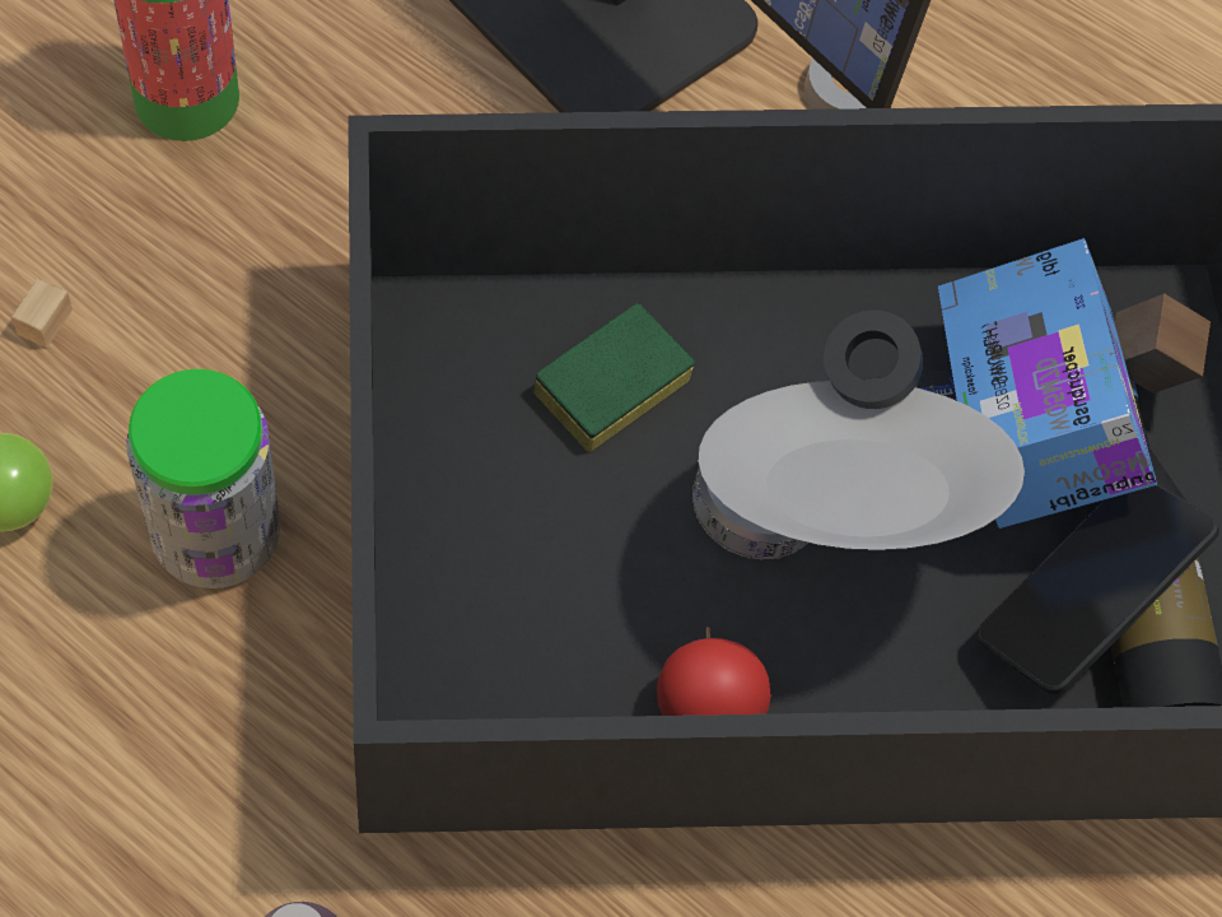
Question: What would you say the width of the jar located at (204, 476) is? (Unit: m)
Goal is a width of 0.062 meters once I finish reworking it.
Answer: 0.079

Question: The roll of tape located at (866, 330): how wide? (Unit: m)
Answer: 0.058

